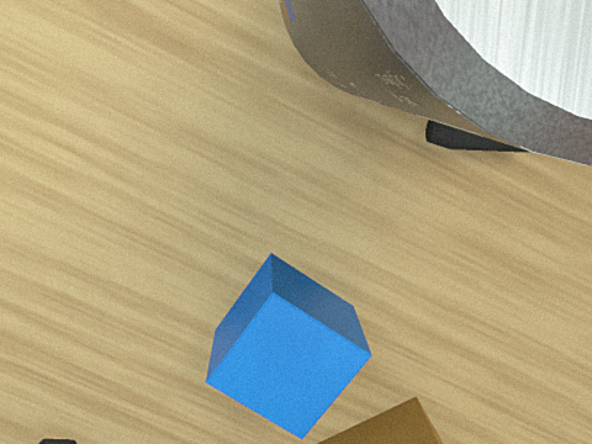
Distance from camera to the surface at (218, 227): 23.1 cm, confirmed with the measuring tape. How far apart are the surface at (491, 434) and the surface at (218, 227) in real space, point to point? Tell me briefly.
It comes to 16.5 cm.
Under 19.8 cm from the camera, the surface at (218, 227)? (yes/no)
no
